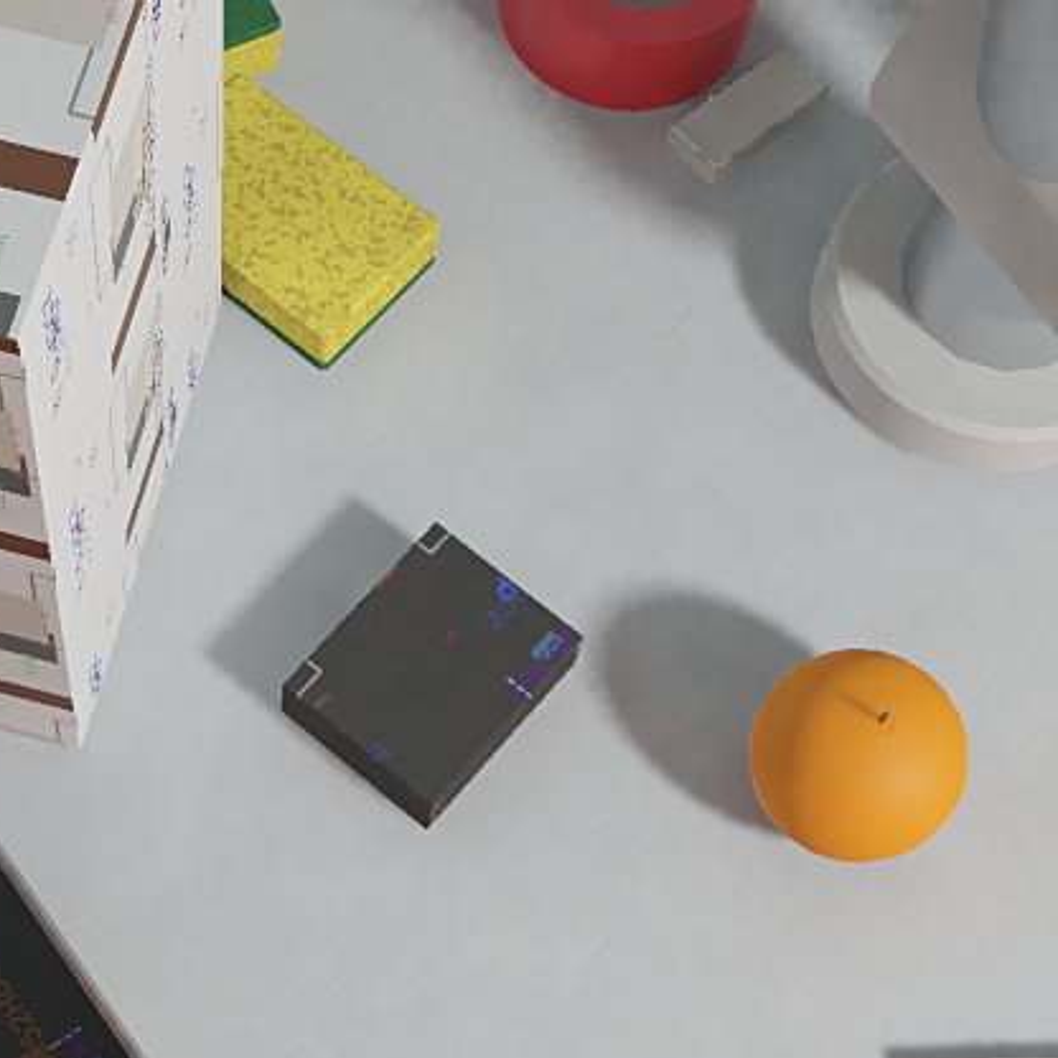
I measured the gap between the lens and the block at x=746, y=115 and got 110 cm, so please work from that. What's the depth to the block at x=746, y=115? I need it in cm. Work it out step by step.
Distance ≈ 110.0 cm (as stated)
Answer: 110.0 cm
